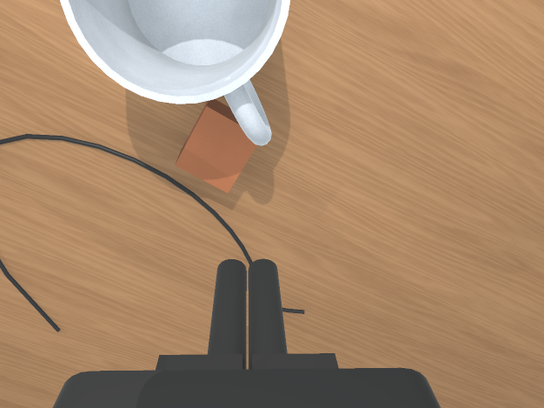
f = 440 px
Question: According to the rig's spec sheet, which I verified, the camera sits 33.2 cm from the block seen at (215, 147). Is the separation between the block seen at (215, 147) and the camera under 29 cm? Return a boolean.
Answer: False

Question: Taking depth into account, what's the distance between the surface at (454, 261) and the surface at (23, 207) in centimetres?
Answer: I get 40.7 cm.

